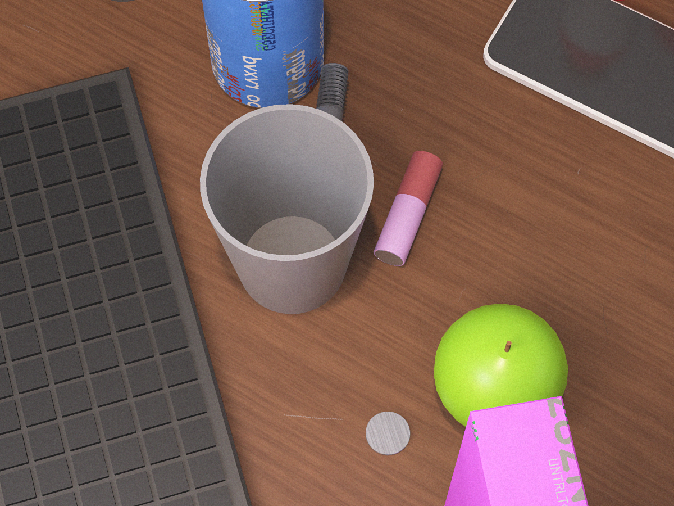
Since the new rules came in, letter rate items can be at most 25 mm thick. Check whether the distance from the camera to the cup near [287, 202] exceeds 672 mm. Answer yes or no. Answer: Yes
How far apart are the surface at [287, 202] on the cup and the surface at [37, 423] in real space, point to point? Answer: Roughly 180 mm in a straight line.
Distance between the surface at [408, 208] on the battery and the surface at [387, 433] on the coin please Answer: Roughly 126 mm.
